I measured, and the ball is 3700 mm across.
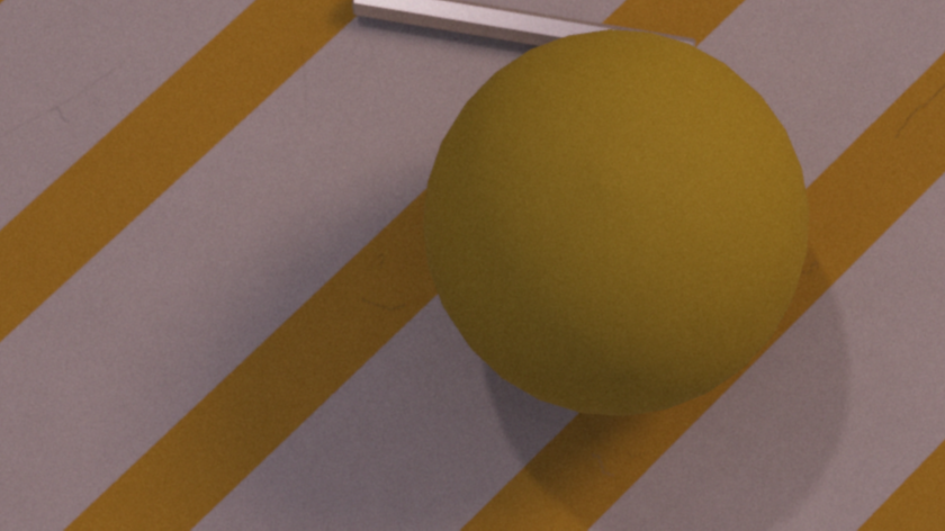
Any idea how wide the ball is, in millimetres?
Roughly 44 mm. The 3700 mm figure must have the wrong number or unit.
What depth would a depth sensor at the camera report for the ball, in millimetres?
219 mm
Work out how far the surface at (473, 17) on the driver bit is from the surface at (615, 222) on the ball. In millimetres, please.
60 mm
